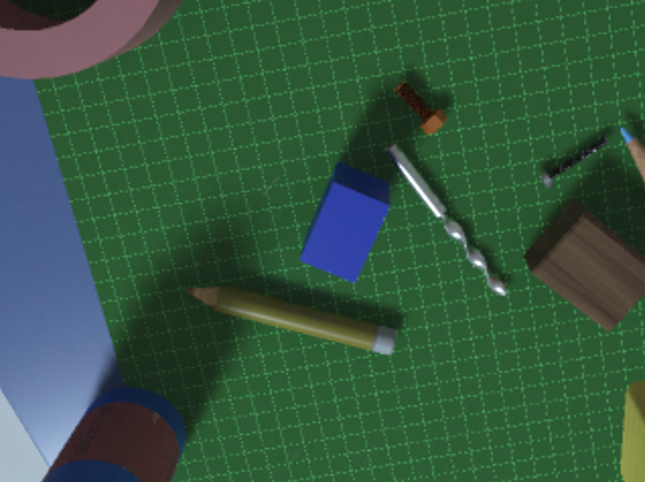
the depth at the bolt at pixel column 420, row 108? 37.2 cm.
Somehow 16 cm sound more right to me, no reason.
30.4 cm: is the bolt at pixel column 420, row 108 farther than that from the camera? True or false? True.
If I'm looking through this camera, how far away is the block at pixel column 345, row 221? 35.6 cm.
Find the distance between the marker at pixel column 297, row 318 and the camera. 39.7 cm.
